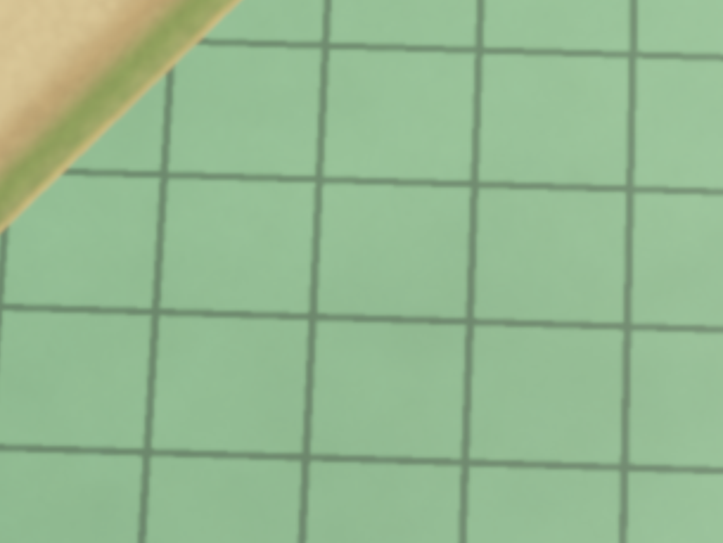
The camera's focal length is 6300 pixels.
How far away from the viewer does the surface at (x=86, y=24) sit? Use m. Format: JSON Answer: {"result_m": 0.685}
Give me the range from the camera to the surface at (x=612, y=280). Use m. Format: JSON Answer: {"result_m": 1.168}
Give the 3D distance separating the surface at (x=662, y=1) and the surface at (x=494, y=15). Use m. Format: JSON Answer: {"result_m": 0.032}
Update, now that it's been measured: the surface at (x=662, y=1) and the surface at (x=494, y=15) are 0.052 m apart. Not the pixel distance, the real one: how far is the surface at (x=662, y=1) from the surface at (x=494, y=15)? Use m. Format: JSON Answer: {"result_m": 0.052}
